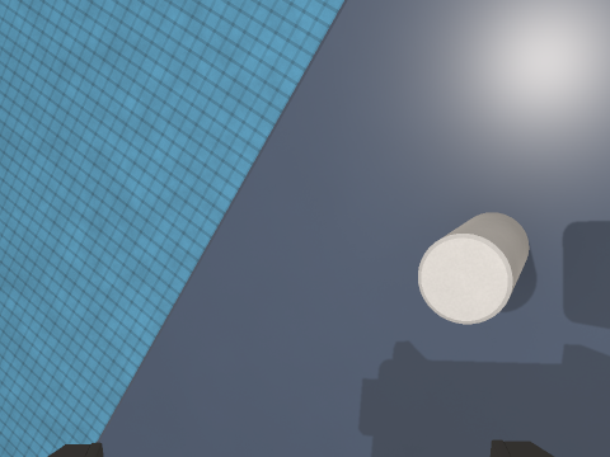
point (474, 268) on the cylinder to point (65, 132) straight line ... 141.2 cm
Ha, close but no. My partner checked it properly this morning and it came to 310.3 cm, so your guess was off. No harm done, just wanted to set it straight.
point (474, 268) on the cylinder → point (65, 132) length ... 310.3 cm
